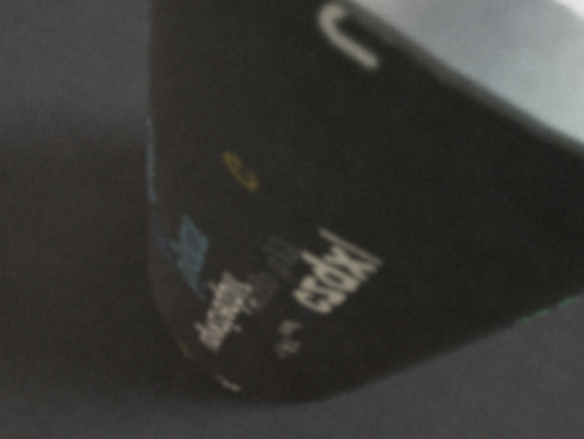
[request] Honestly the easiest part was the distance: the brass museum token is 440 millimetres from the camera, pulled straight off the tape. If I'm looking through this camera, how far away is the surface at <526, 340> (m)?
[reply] Around 0.157 m
